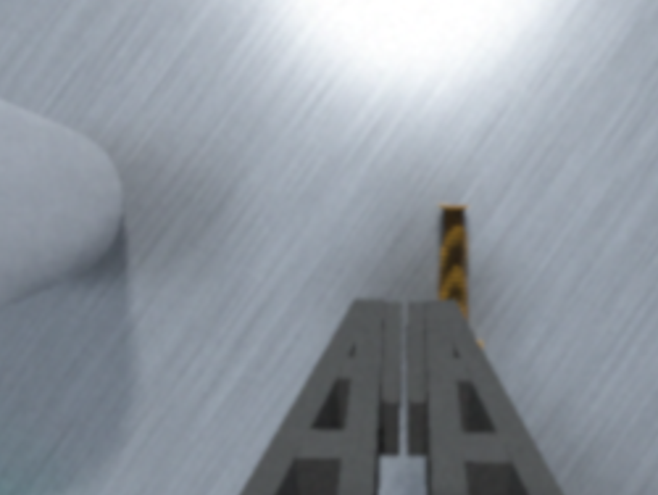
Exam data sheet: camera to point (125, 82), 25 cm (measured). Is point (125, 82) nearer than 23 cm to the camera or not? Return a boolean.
False
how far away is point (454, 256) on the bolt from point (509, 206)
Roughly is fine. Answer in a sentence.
I get 3 cm.
